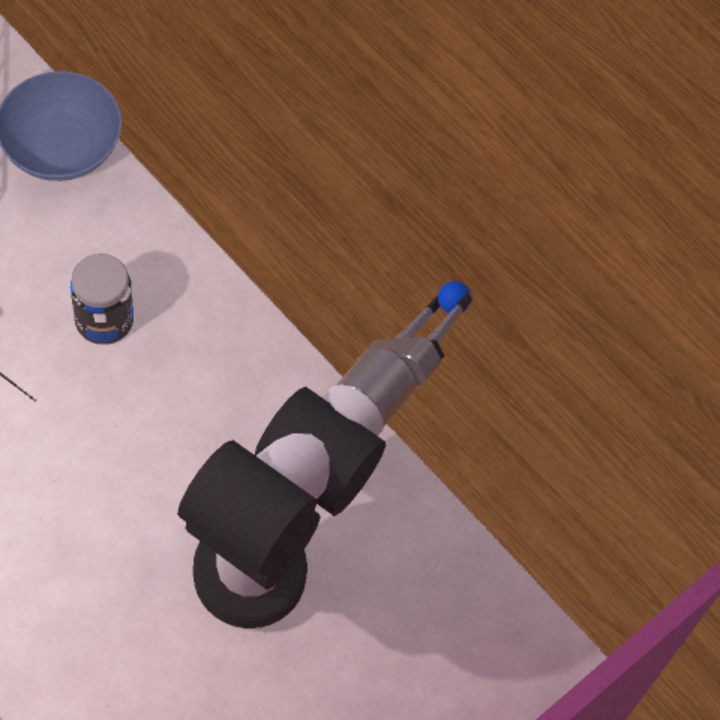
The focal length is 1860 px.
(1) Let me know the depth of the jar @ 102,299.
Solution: Roughly 2.18 m from the viewpoint.
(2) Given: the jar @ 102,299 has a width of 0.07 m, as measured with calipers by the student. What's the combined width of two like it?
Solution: Going by the figure you gave, it's 0.14 m.
